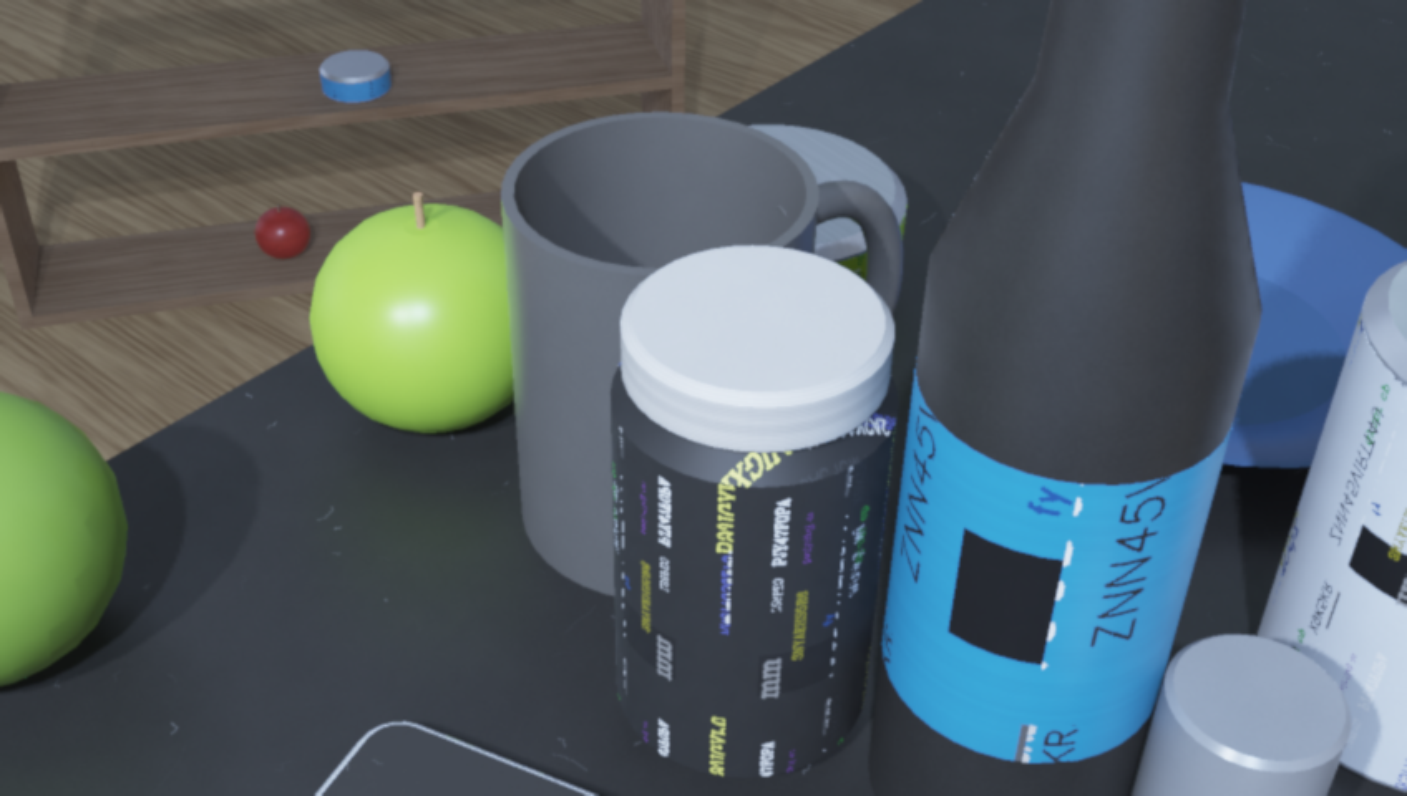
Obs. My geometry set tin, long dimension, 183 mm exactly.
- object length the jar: 121 mm
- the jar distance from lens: 324 mm
